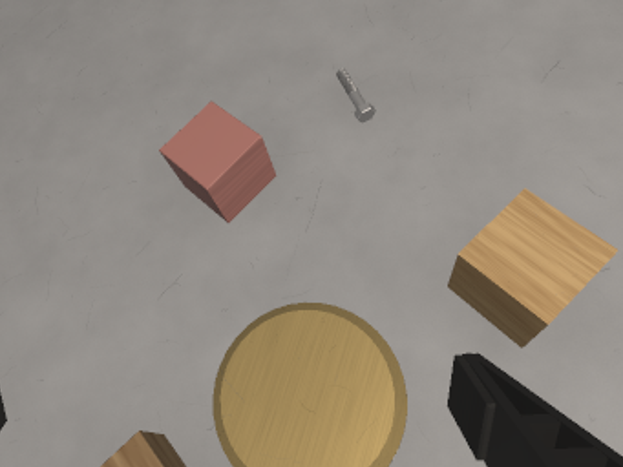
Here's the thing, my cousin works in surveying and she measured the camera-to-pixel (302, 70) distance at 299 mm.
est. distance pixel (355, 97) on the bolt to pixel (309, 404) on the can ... 190 mm.
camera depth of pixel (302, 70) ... 299 mm.
